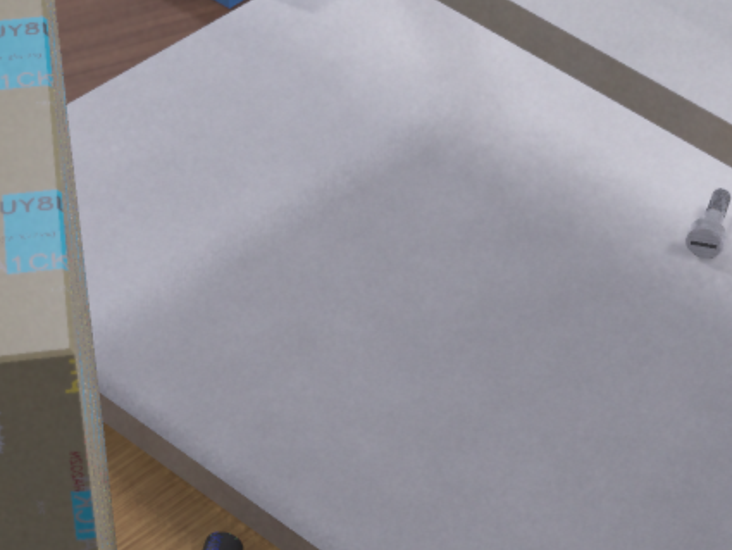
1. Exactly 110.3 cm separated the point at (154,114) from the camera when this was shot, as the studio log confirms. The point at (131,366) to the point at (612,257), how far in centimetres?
15.9
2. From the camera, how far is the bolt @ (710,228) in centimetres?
102.7
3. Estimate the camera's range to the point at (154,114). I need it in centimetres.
110.3
